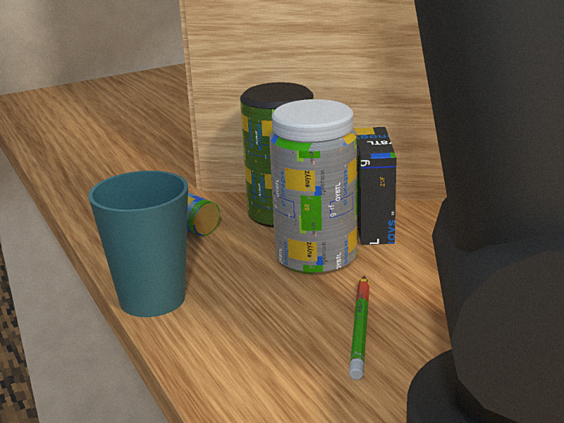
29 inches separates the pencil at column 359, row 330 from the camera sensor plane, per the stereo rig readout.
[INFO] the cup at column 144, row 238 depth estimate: 29.2 inches
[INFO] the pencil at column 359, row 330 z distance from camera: 29 inches
